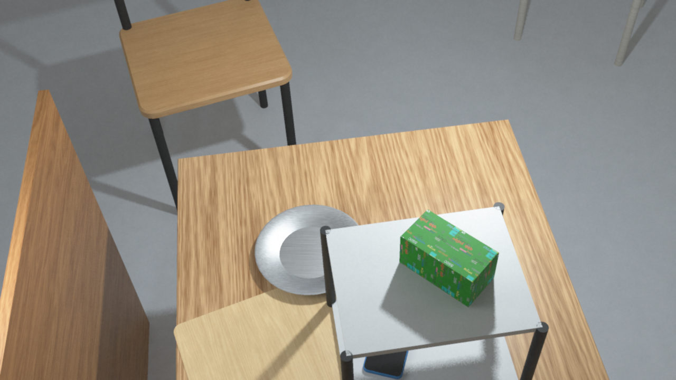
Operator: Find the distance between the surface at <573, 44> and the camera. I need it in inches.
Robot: 115.3
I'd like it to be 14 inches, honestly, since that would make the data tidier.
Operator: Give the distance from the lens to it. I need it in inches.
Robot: 115.3
